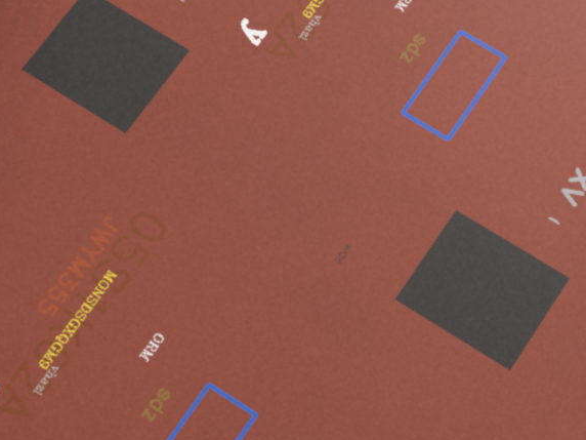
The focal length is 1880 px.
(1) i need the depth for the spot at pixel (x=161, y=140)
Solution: 31.8 cm
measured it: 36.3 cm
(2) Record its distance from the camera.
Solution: 36.3 cm
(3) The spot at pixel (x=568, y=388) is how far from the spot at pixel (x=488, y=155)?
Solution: 4.8 cm
